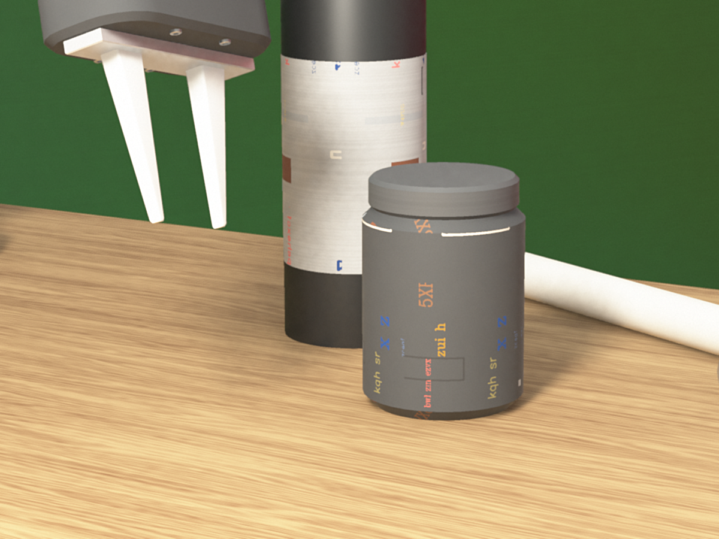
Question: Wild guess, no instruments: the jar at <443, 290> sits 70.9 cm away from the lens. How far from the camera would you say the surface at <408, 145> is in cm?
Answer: 109.2

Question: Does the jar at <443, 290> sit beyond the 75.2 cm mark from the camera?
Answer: Yes.

